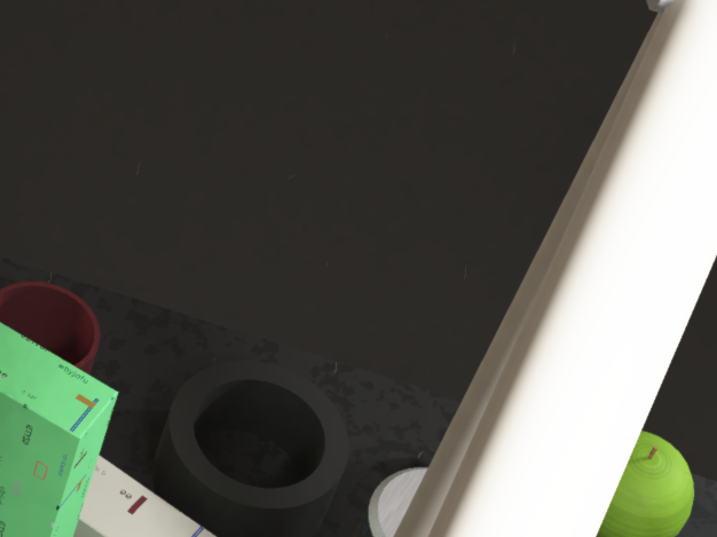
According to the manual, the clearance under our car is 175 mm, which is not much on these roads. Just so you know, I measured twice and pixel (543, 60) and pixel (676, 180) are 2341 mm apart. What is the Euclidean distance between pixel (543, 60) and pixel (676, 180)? 2341 mm.
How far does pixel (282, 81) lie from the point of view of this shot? 3118 mm.
